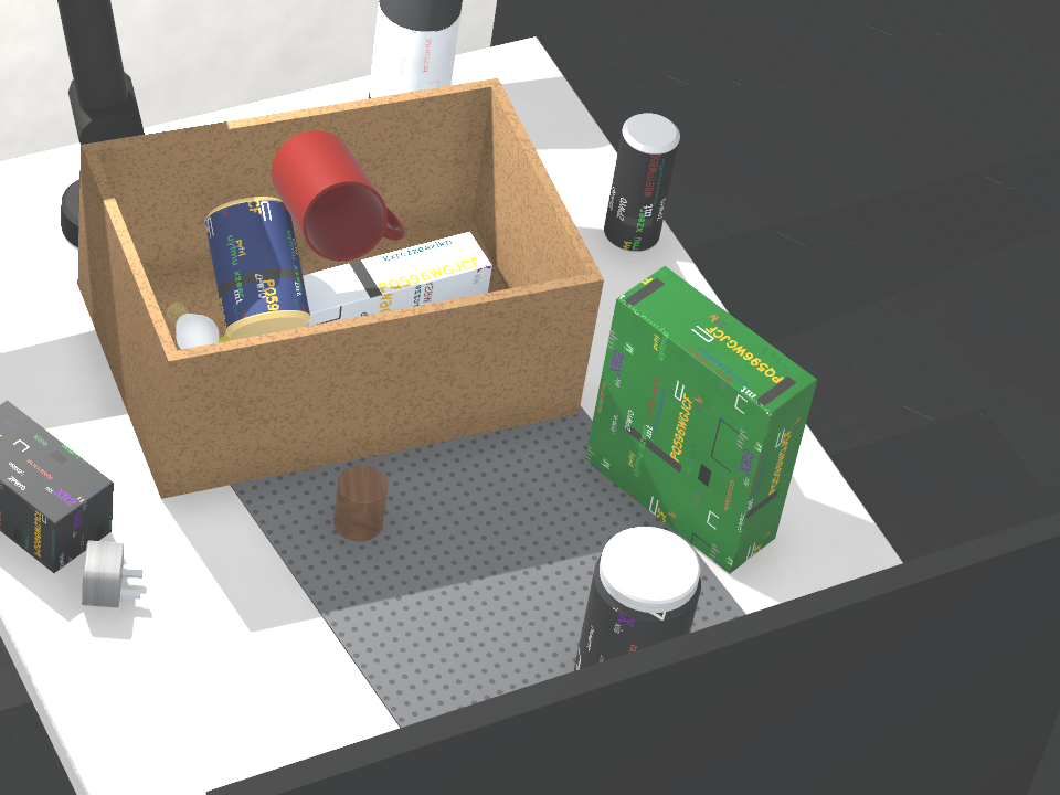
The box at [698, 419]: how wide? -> 0.19 m.
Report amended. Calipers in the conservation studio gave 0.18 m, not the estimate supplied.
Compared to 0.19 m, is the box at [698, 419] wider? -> No.
